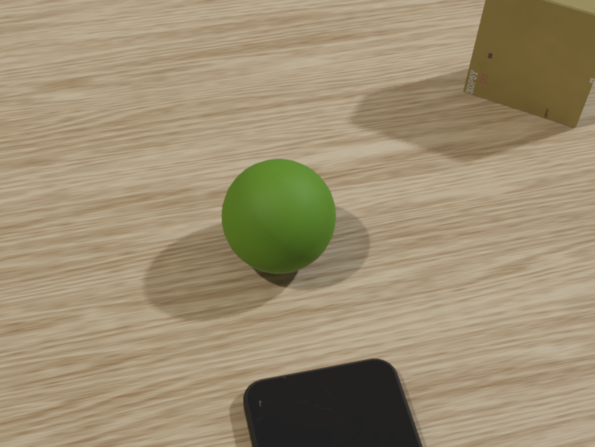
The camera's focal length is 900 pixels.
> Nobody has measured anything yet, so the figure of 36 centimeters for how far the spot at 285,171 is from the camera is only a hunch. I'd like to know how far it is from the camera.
42.8 centimeters
